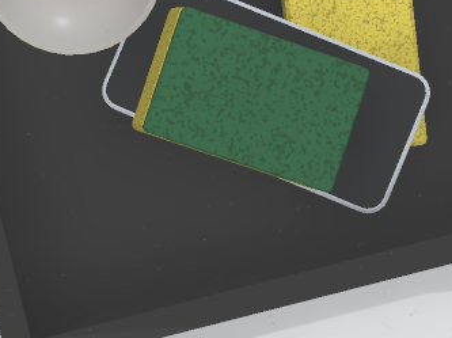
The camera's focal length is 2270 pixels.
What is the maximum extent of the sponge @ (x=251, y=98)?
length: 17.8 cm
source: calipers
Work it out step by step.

Actual size = 17.8 cm (as stated)
So the length is 17.8 cm.
